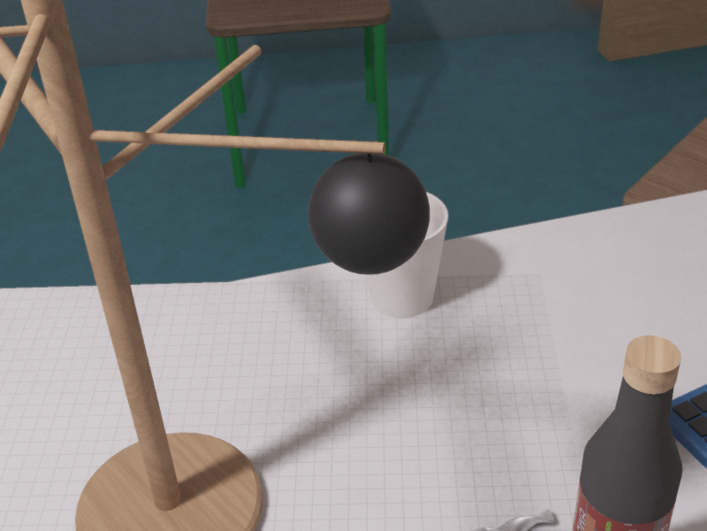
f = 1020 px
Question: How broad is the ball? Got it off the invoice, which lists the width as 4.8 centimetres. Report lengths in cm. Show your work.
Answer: Real size: about 4.8 cm (given)
Answer: 4.8 cm
